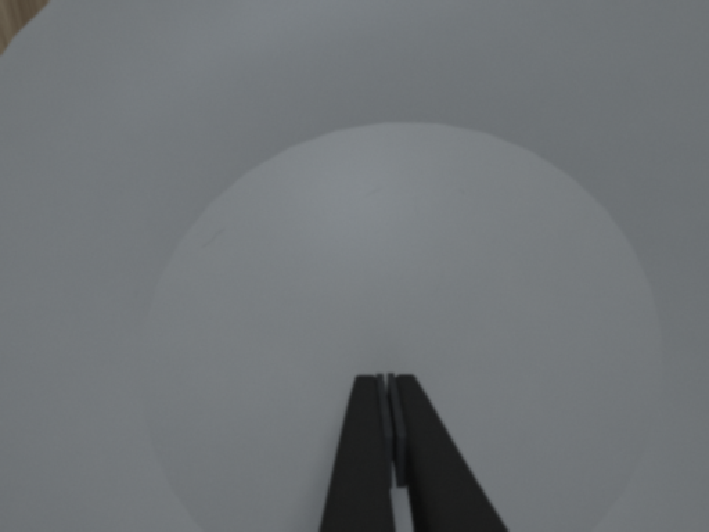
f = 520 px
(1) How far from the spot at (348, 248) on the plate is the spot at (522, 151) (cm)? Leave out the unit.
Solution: 5
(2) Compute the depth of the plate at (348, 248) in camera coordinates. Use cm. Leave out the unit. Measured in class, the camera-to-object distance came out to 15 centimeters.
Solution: 15
